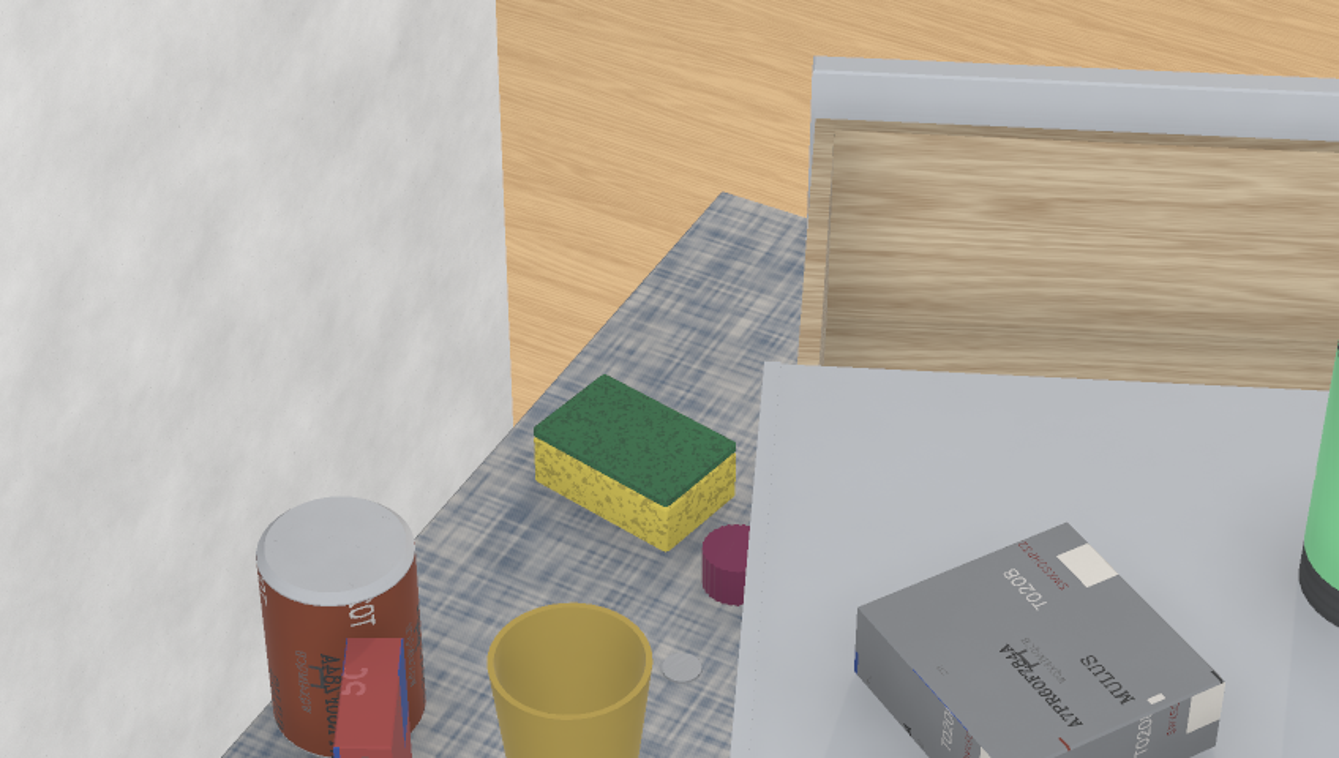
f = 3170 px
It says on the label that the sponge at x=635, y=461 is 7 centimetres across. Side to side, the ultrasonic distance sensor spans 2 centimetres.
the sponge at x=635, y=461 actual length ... 10 centimetres
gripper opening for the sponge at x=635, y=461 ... 7 centimetres
